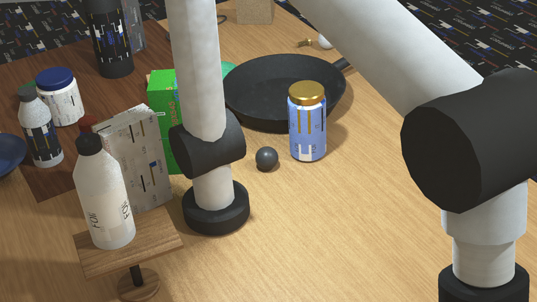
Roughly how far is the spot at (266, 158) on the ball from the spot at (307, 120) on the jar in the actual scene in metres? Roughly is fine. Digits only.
0.09
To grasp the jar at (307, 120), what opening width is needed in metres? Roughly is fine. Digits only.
0.06
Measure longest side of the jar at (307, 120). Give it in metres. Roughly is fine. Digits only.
0.14
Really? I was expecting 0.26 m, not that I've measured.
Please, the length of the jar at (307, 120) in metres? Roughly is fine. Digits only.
0.14
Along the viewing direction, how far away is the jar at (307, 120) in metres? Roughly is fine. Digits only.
1.07
